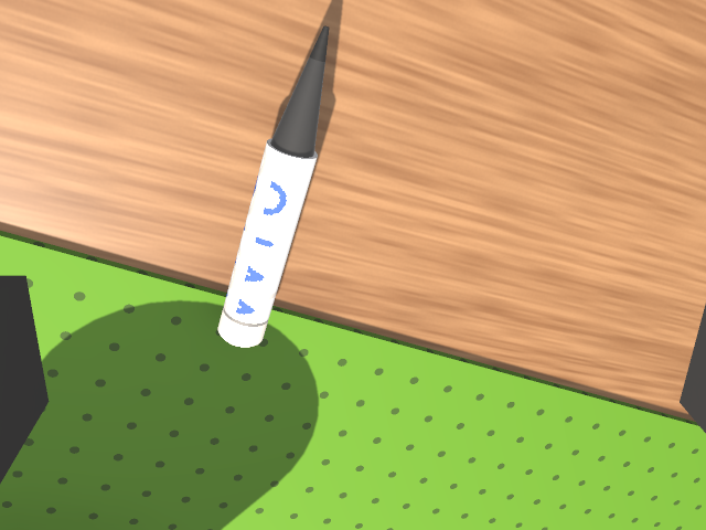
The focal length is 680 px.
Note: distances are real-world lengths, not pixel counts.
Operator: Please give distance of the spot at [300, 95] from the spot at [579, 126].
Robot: 8 cm
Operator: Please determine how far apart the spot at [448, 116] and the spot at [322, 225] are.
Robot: 4 cm
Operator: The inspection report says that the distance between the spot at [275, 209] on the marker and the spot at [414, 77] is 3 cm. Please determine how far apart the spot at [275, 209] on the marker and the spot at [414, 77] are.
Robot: 3 cm
